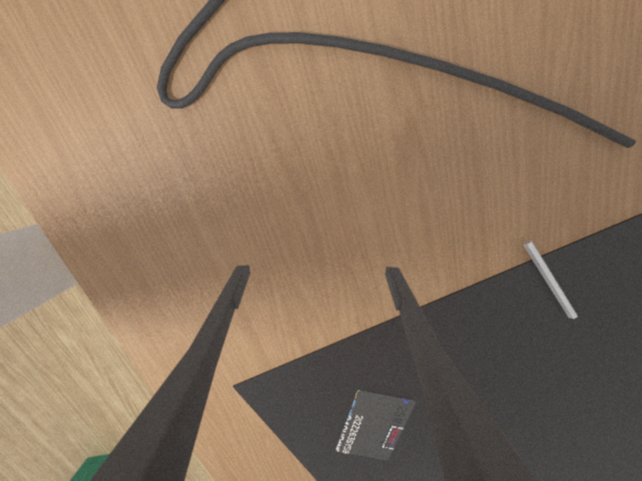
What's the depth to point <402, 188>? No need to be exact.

17 centimeters

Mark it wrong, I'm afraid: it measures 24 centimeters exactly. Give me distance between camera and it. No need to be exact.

24 centimeters

